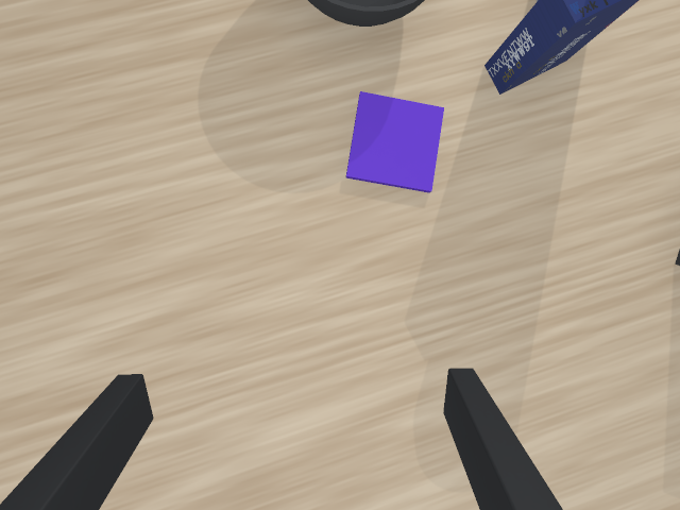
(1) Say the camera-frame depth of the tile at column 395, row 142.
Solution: 27.2 cm
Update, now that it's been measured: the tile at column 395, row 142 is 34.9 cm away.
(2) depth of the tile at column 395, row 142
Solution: 34.9 cm
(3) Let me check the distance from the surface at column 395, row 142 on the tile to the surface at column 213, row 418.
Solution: 30.7 cm
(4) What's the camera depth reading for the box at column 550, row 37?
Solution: 28.2 cm
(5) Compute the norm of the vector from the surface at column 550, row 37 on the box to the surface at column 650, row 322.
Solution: 29.1 cm
